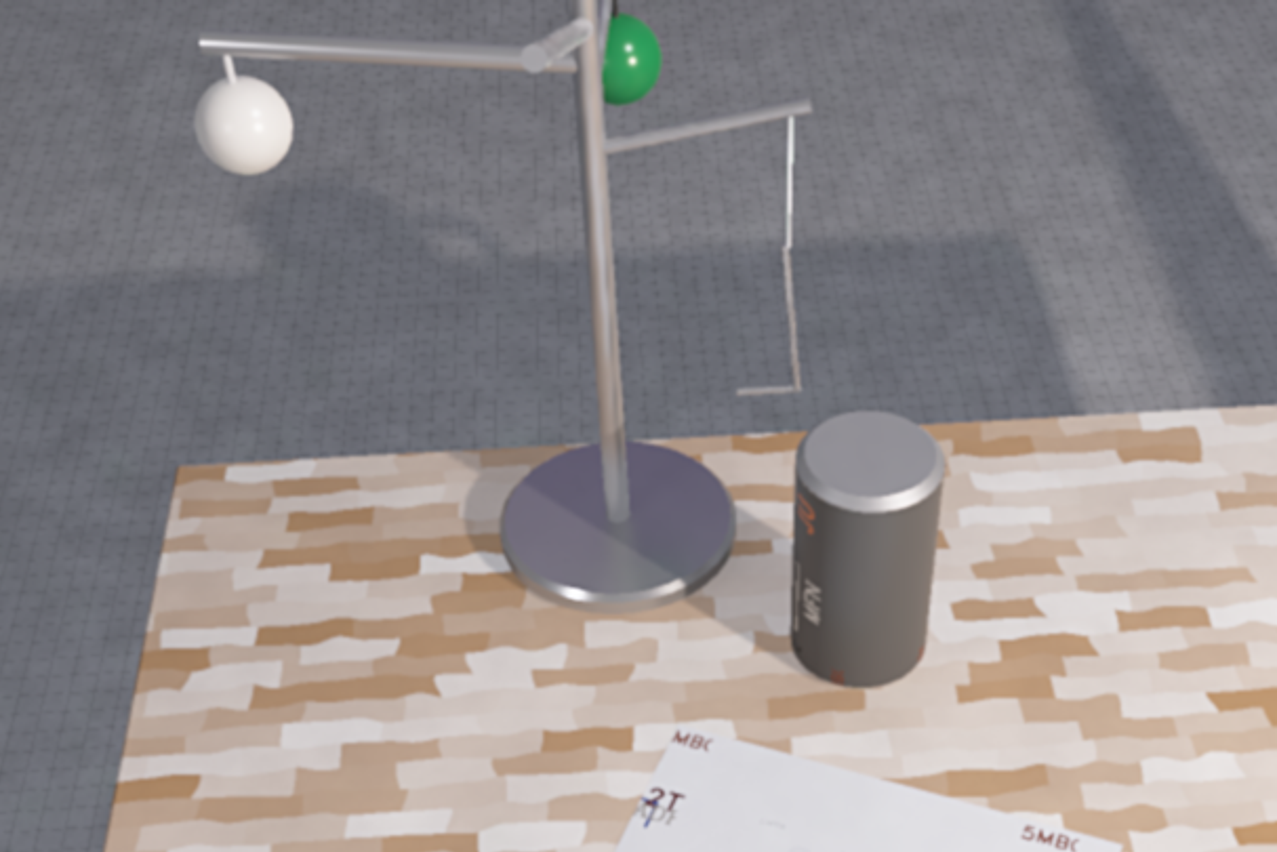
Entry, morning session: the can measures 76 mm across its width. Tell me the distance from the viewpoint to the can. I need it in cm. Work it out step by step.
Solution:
True size = 7.6 cm, as given
Edges: (794, 545), (935, 554)
Size in the image = √((935 - 794)² + (554 - 545)²) = 141 px
Focal length ≈ 1810 px
Distance from the camera = focal length · true size / size in the image = 1810 · 7.6 / 141 = 97.6 cm
